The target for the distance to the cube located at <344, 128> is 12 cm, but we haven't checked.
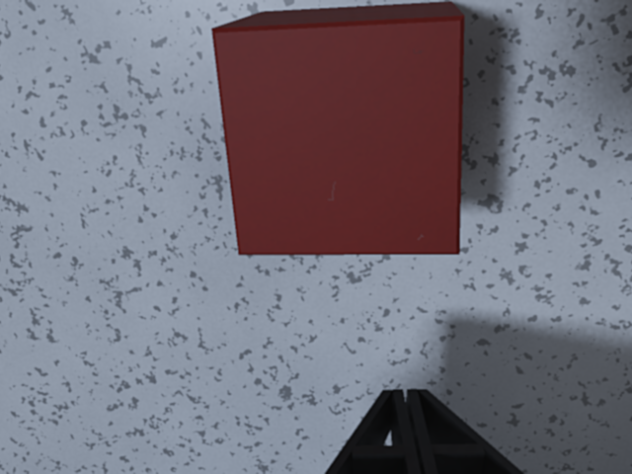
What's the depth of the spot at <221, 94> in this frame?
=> 9.8 cm
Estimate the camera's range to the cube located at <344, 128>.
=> 9.7 cm
